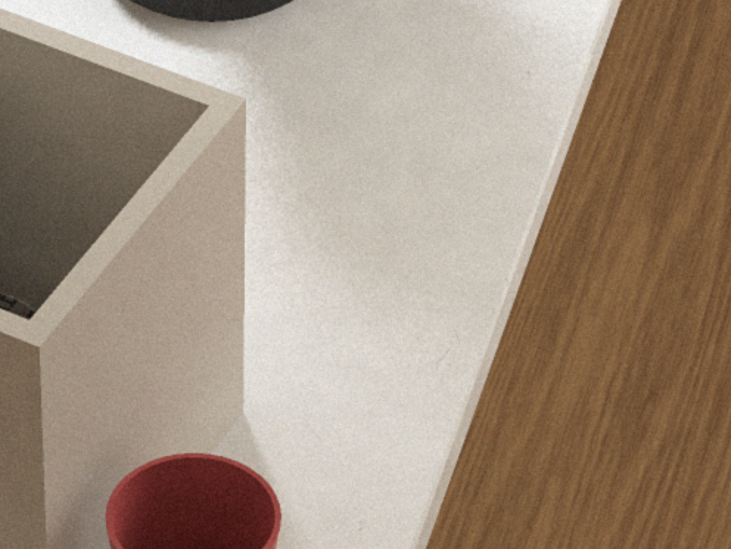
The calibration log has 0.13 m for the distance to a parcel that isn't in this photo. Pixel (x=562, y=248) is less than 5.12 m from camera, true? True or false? true
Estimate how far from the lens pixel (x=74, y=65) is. Its depth is about 2.29 m.
